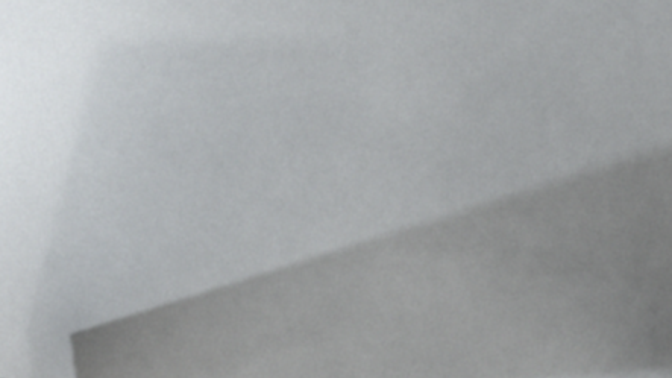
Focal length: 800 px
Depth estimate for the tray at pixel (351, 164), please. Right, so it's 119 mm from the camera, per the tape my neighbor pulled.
119 mm
